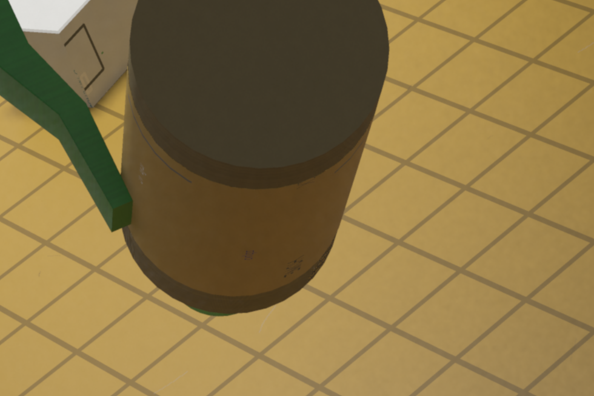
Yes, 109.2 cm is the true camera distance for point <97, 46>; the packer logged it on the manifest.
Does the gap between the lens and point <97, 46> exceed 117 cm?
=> no
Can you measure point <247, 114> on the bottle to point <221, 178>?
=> It comes to 1.6 cm.
